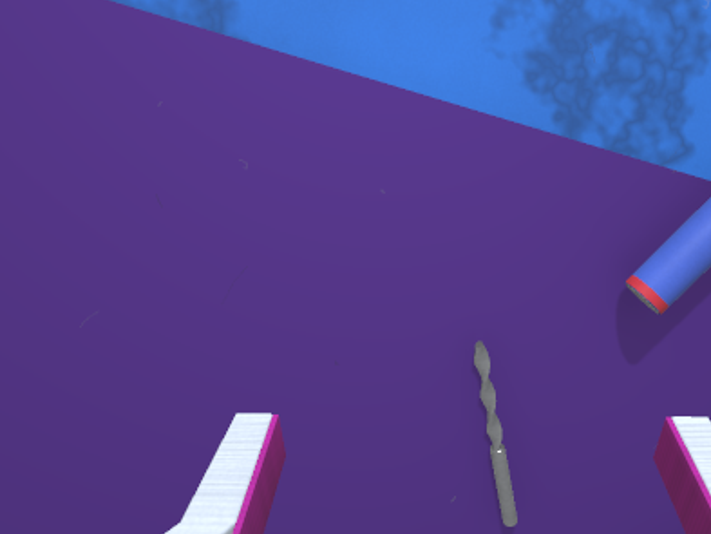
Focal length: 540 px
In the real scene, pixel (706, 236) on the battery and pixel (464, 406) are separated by 91 millimeters, point to point.
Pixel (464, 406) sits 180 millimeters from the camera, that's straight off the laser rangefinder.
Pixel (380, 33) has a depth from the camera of 153 millimeters.
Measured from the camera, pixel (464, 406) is 180 millimeters away.
